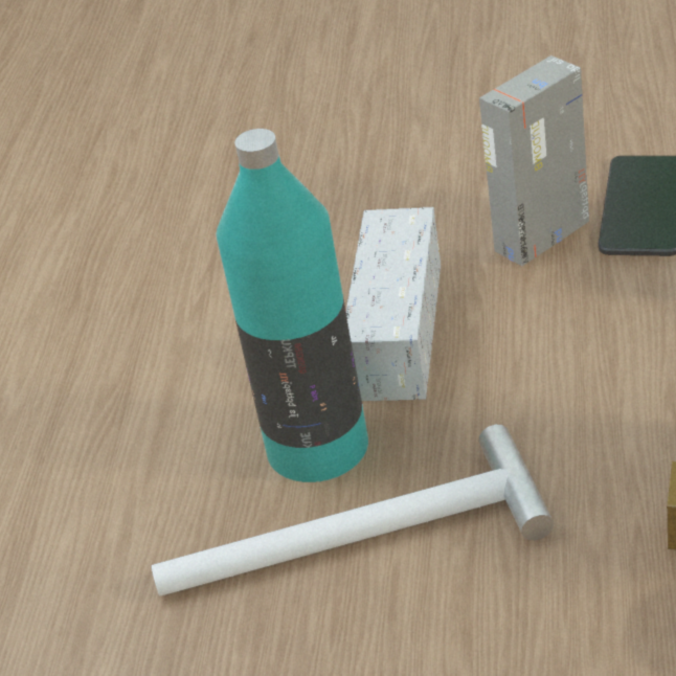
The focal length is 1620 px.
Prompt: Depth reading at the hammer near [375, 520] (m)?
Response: 1.27

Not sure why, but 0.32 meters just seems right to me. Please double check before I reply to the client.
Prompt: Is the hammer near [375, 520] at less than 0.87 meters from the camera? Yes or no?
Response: no

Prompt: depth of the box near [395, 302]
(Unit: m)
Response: 1.41

